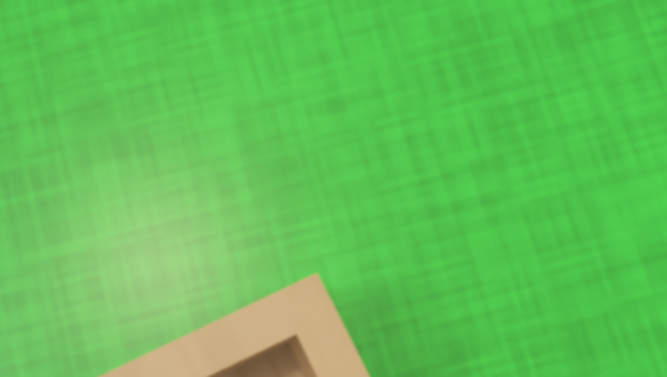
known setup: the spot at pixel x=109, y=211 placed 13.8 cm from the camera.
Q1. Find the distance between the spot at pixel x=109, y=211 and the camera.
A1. 13.8 cm

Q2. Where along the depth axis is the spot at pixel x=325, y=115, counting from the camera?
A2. roughly 14.7 cm

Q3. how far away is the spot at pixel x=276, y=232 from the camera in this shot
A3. roughly 14 cm

